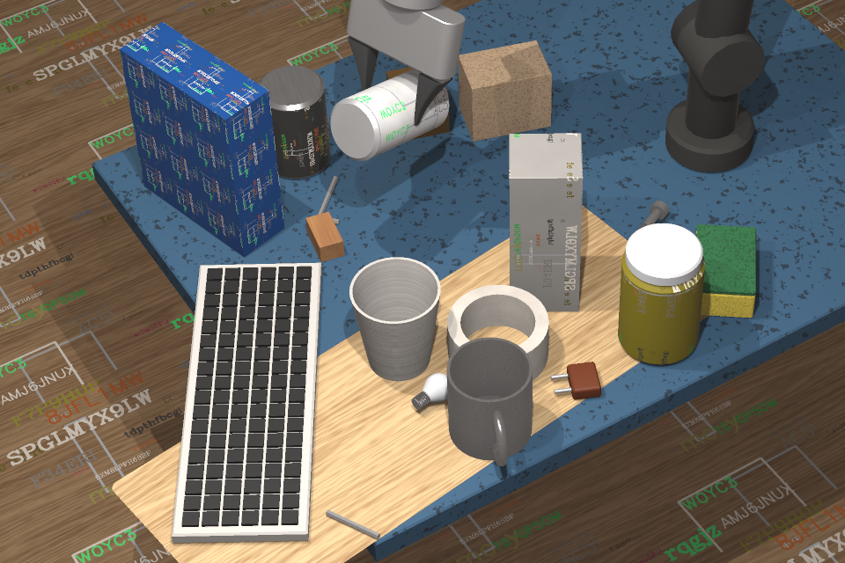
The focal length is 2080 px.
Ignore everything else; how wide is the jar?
0.08 m

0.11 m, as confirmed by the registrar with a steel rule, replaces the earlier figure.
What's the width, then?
0.11 m

